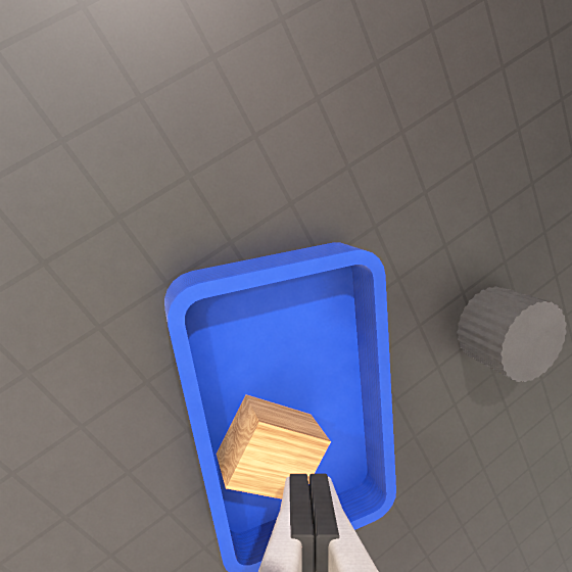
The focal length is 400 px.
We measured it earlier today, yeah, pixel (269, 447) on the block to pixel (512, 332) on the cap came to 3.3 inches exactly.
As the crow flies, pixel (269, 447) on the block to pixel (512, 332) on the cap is 3.3 inches.
